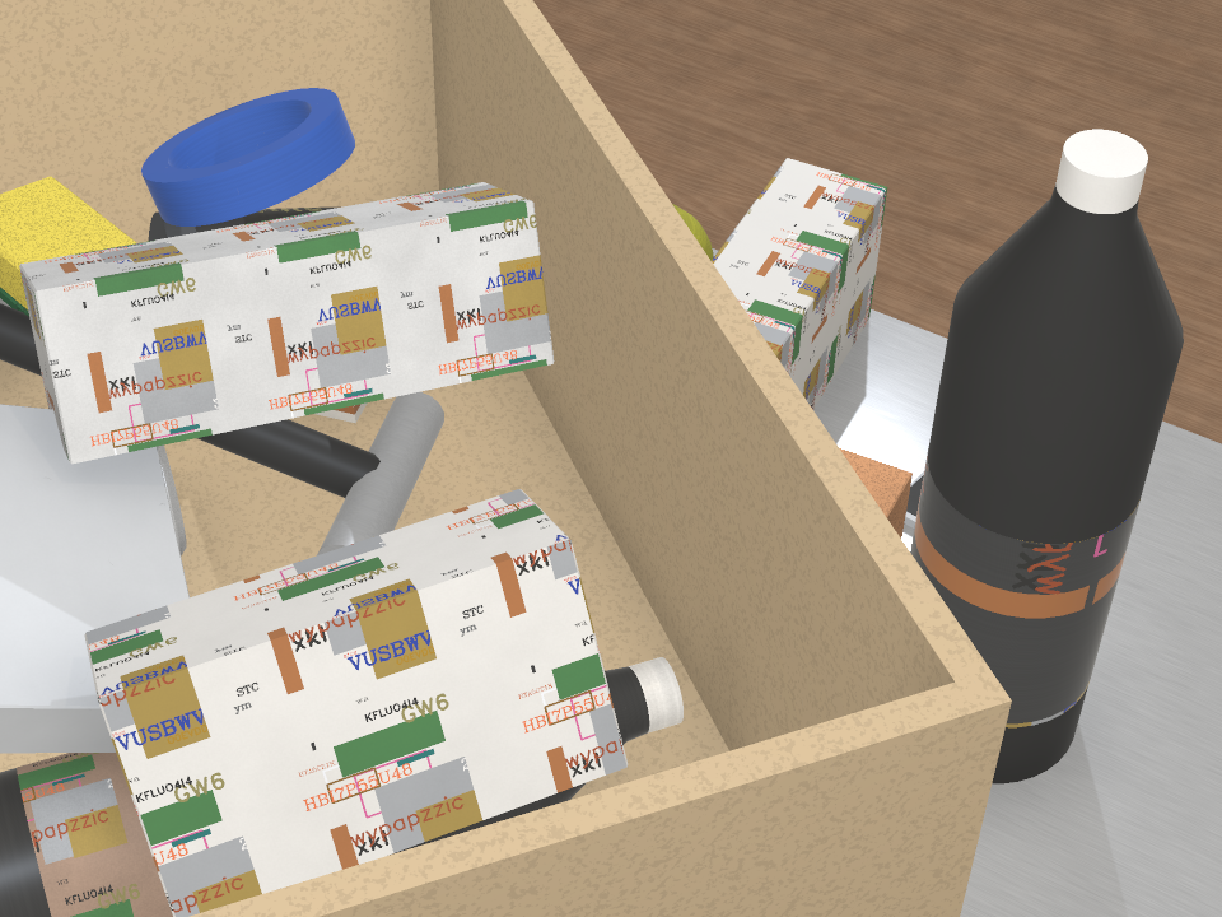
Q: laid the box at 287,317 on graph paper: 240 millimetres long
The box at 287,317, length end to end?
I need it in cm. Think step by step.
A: True span = 24.0 cm (given)
No estimate is needed, so the answer is 24.0 cm.
